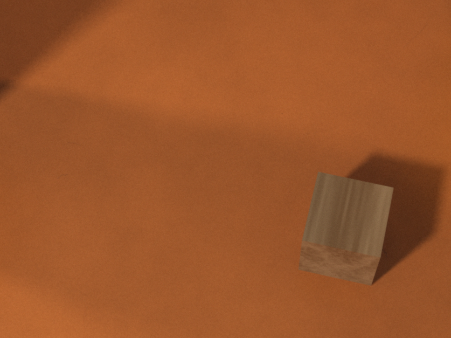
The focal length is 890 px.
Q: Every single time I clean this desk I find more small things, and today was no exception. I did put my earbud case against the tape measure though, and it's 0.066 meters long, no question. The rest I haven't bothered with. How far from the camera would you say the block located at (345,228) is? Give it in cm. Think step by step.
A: Actual size: about 2.6 cm
Endpoints: (307, 220), (384, 237)
Size in pixels = sqrt((384 - 307)^2 + (237 - 220)^2) = 79 px
Depth = focal length * actual size / size in pixels = 890 * 2.6 / 79 = 29.3 cm
